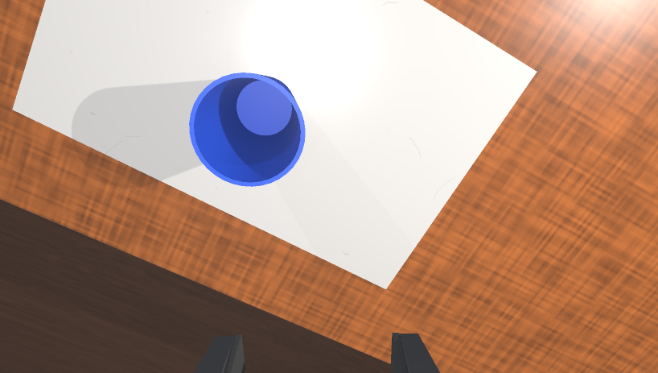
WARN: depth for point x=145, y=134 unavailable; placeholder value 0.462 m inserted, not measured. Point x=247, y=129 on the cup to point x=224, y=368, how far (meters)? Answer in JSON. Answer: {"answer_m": 0.28}
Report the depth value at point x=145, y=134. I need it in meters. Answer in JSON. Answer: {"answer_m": 0.369}
